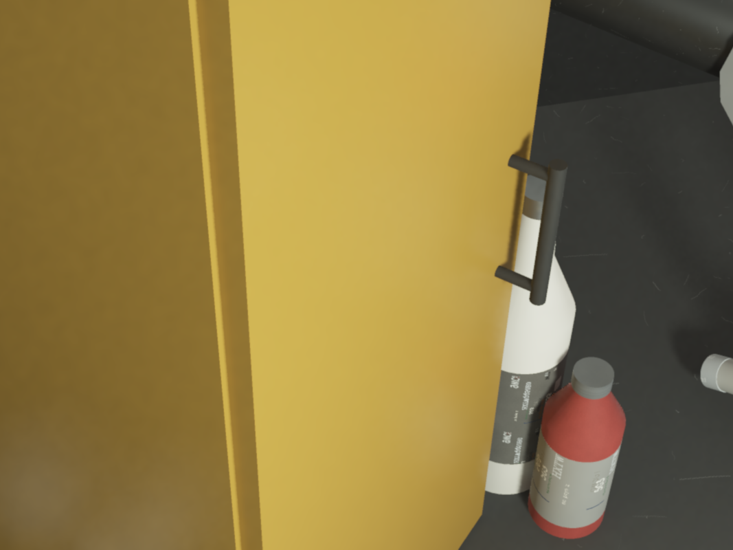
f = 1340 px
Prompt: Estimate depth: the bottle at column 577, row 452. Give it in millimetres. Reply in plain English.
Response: Its depth is about 999 millimeters.

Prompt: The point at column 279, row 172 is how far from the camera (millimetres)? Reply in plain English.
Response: Estimated at 541 millimeters.

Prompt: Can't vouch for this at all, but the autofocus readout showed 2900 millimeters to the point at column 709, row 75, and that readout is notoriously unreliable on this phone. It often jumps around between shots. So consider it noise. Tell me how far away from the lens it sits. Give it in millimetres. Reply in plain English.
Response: The depth is 2836 millimeters.

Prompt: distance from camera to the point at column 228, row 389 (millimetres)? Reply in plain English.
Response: 613 millimeters.

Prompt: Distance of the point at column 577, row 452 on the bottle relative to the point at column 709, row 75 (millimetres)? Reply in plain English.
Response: Approximately 2001 millimeters.

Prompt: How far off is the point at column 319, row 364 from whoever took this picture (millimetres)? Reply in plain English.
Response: 658 millimeters, roughly.

